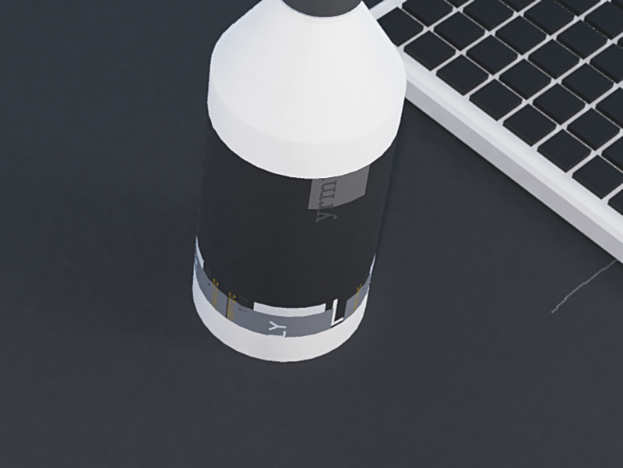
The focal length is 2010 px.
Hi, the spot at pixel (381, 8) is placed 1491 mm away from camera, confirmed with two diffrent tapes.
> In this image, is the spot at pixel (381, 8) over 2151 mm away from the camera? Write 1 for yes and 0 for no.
0
